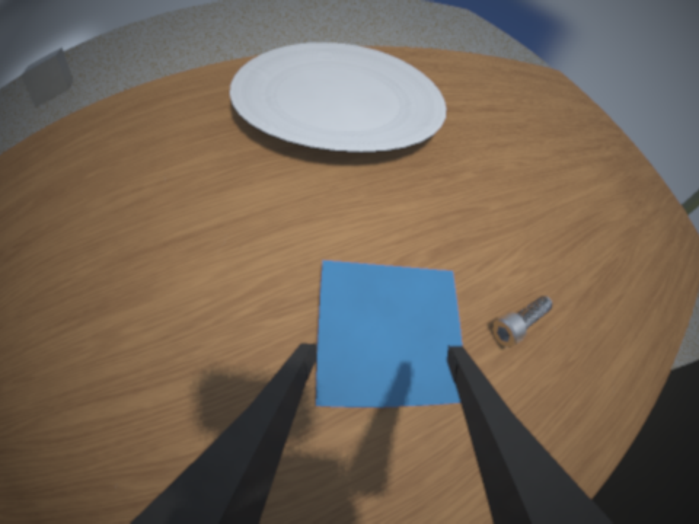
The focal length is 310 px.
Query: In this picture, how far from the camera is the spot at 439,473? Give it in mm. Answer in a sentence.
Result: Seen from the camera, the spot at 439,473 lies at a depth of 166 millimetres.
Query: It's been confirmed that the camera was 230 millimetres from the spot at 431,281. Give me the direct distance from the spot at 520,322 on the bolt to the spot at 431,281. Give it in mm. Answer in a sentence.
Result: The spot at 520,322 on the bolt and the spot at 431,281 are 76 millimetres apart.
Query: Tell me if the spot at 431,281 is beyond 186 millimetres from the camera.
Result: Yes.
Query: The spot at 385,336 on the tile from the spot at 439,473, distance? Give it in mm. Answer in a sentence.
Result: Measured in 3D, the distance from the spot at 385,336 on the tile to the spot at 439,473 is 105 millimetres.
